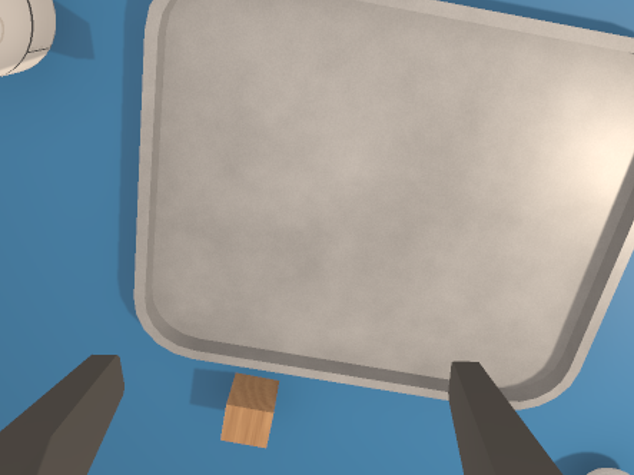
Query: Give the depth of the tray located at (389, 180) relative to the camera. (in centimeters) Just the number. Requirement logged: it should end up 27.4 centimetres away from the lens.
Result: 25.1
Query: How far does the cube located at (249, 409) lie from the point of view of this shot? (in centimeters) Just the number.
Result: 28.7
